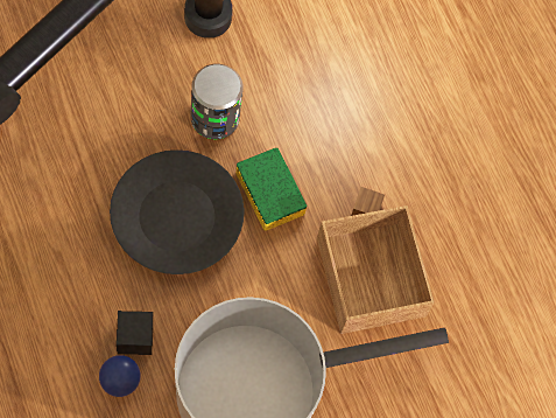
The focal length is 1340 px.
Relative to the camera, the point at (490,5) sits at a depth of 2.1 m.
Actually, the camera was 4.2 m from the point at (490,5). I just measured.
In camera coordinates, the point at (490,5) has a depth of 4.2 m.
